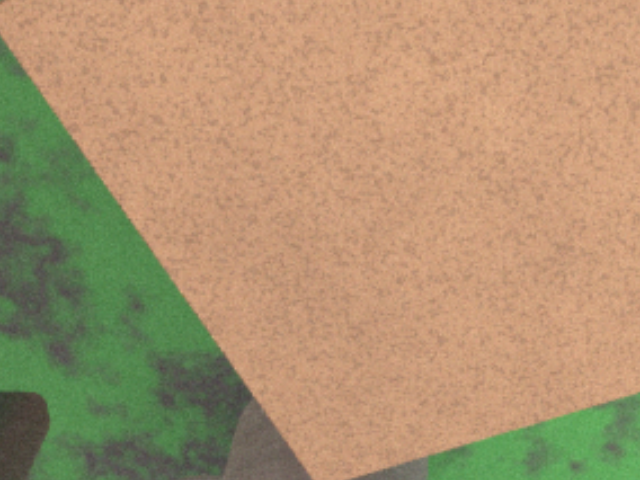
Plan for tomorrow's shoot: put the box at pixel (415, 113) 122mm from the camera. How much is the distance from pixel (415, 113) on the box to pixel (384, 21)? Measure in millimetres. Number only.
22

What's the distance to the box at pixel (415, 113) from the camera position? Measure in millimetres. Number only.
209

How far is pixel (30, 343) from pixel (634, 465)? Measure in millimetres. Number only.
245

